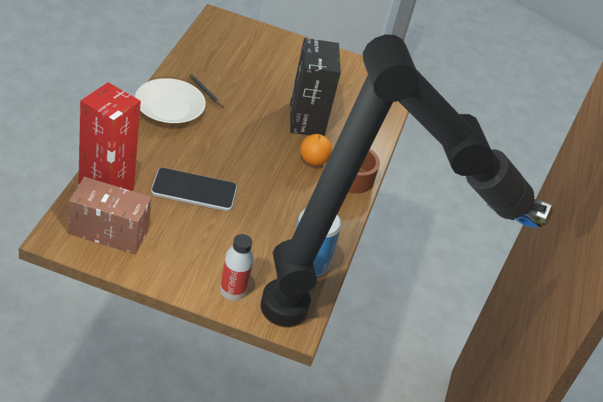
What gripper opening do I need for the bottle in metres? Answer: 0.04m.
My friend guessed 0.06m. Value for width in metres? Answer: 0.04m.
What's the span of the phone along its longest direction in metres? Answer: 0.15m.
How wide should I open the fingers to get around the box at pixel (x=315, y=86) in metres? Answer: 0.09m.
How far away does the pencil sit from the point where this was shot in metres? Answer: 1.96m.
